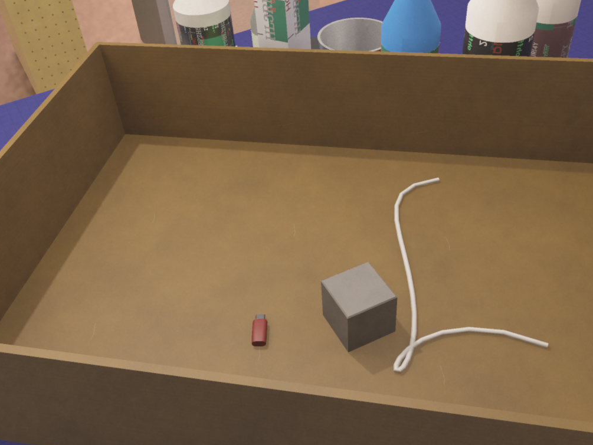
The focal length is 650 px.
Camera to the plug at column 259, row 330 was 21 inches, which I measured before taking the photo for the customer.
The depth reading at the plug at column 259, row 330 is 21 inches.
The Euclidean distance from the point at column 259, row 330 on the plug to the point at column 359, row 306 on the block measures 3.5 inches.
